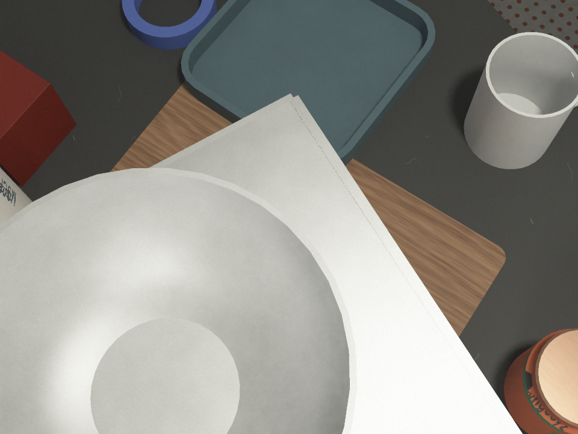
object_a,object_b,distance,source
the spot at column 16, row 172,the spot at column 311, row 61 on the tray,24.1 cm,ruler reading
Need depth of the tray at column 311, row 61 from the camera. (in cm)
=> Around 61.3 cm
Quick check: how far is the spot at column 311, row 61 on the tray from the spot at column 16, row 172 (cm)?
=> 24.1 cm
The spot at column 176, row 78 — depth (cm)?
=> Around 61.5 cm
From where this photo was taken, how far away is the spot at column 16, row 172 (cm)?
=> Around 56.9 cm
